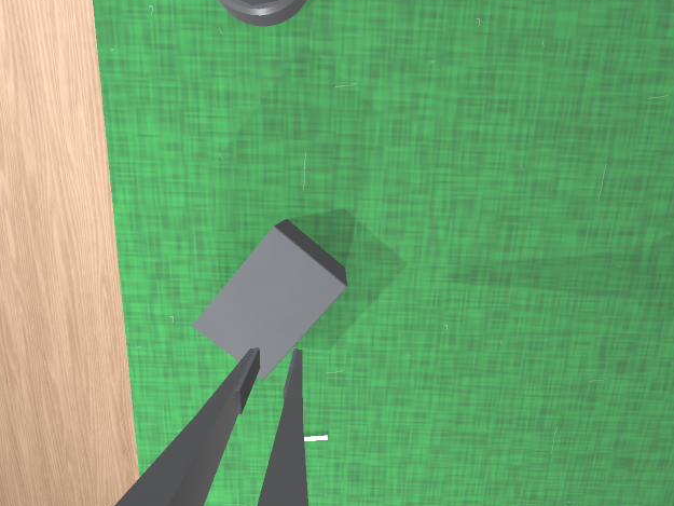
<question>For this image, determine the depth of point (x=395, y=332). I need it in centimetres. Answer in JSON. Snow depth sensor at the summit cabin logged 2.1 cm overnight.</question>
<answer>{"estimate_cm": 31.9}</answer>
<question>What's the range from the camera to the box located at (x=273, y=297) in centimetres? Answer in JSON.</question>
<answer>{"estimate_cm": 24.6}</answer>
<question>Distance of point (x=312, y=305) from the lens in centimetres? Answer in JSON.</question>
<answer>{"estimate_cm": 24.7}</answer>
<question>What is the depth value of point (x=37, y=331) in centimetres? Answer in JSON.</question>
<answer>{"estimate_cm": 105.3}</answer>
